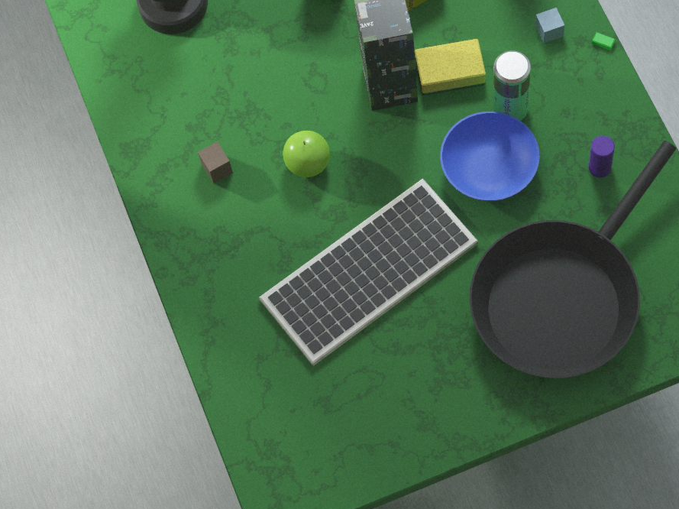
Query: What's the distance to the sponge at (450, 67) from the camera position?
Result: About 2.74 m.
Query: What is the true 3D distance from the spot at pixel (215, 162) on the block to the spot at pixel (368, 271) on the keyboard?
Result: About 0.28 m.
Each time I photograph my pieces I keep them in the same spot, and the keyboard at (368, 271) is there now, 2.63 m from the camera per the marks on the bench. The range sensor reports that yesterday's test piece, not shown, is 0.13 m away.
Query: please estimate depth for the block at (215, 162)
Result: About 2.69 m.
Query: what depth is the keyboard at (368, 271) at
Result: 2.63 m.
